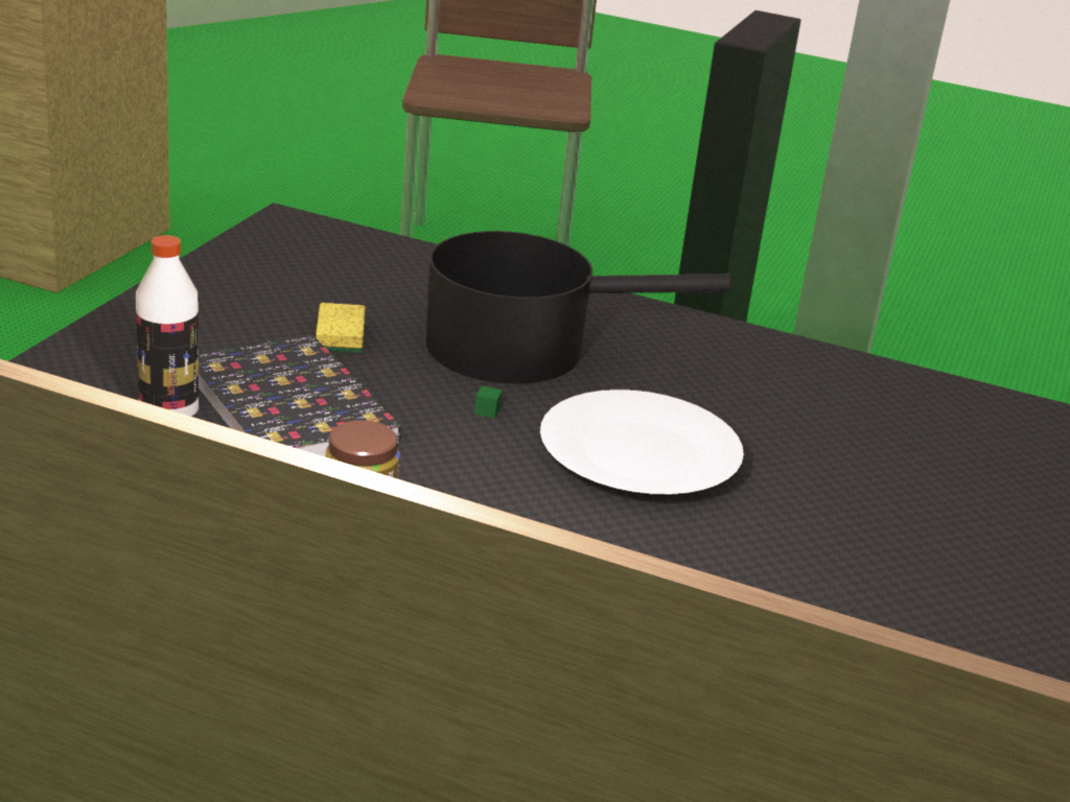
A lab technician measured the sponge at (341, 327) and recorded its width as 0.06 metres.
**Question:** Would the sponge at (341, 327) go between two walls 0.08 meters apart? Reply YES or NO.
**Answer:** YES

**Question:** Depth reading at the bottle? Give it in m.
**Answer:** approximately 1.73 meters

